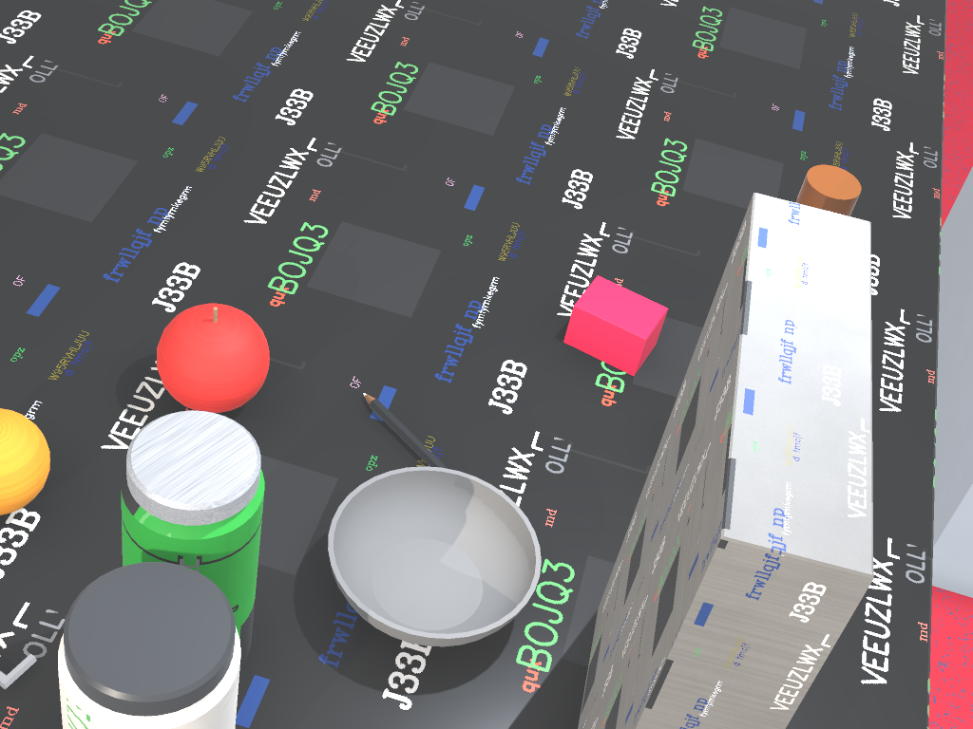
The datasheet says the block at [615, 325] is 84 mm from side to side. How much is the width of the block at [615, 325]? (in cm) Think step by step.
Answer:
Physical size = 8.4 cm (from the question)
So the width is 8.4 cm.
